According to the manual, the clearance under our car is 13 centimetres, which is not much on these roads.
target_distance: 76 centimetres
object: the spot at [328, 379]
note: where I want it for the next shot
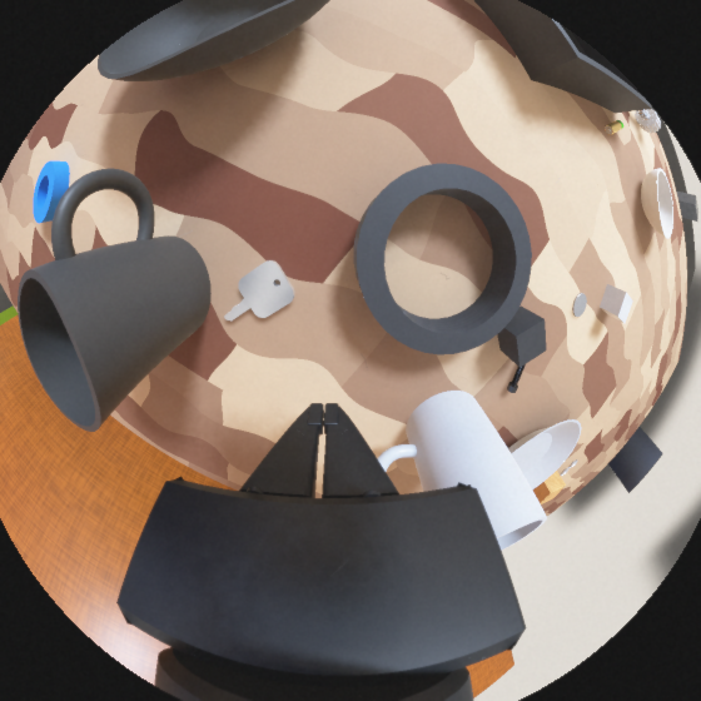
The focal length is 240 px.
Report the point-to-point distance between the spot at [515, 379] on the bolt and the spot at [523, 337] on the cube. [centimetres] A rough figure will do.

6 centimetres

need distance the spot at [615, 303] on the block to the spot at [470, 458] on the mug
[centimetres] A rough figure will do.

21 centimetres

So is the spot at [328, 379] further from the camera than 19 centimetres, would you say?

no

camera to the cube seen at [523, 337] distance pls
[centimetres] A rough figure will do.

12 centimetres

